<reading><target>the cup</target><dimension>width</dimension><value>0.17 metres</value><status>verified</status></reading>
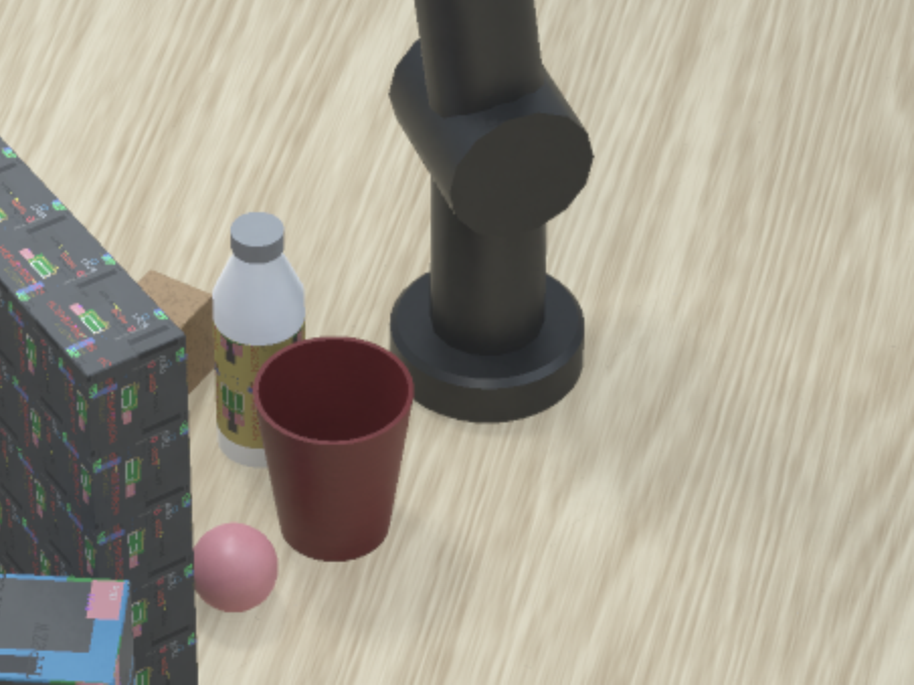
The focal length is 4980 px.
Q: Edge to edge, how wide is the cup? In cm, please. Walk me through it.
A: Physical size ≈ 17.0 cm (as stated)
So the width is 17.0 cm.
